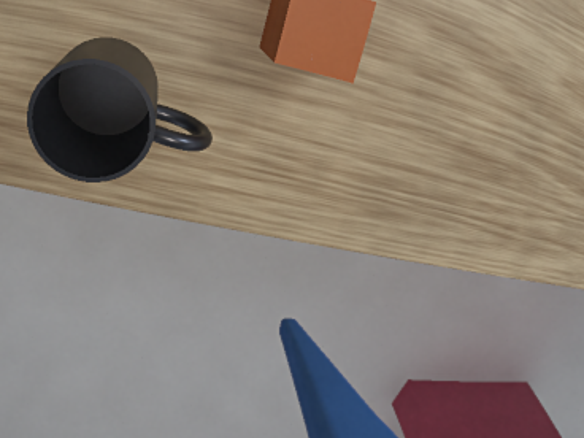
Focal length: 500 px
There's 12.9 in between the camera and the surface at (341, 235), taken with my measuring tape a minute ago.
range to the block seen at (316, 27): 8.6 in
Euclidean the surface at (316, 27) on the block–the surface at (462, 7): 4.4 in
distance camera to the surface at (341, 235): 12.9 in
